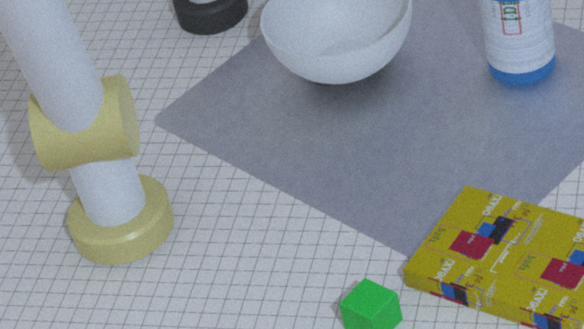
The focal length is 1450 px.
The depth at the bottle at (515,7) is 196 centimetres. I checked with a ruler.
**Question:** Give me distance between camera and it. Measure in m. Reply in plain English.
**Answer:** The distance between the lens and the bottle at (515,7) is 1.96 m.

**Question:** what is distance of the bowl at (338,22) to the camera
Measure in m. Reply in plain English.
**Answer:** The bowl at (338,22) has a depth from the camera of 2.21 m.

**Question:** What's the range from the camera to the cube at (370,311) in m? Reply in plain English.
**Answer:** Along the camera's viewing axis, the cube at (370,311) is 1.71 m out.

